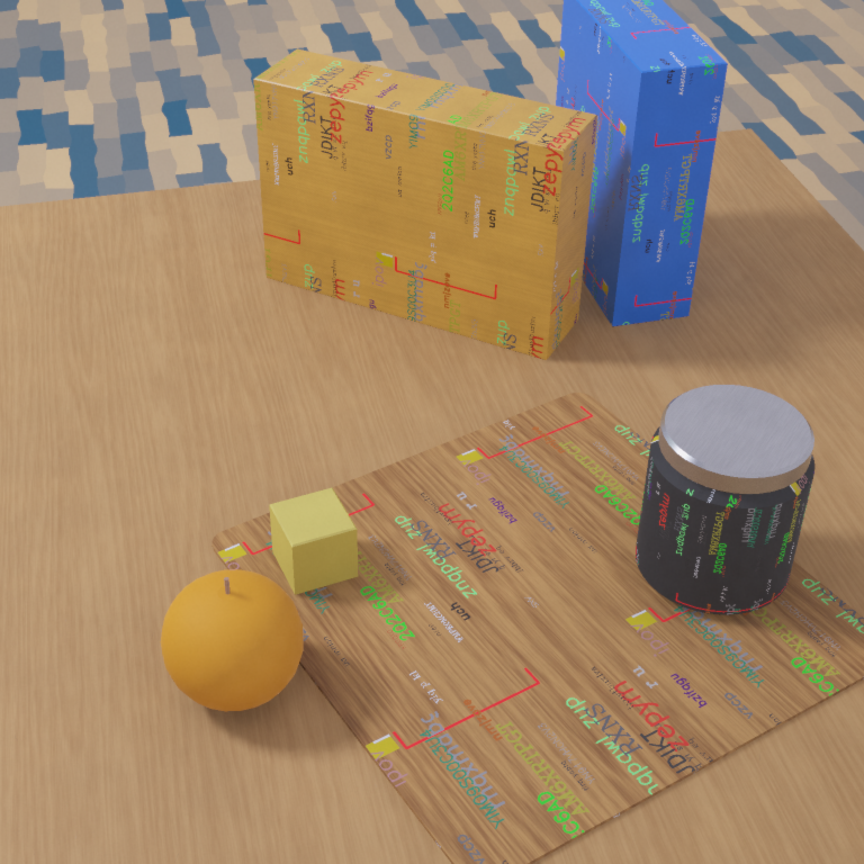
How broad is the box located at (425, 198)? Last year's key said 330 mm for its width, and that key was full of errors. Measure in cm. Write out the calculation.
Depth: about 101.4 cm
Edge pixels: (260, 169), (585, 240)
Size in pixels = sqrt((585 - 260)^2 + (240 - 169)^2) = 333 px
Focal length: about 1410 px
True size = depth * size in pixels / focal length = 101.4 * 333 / 1410 = 23.9 cm
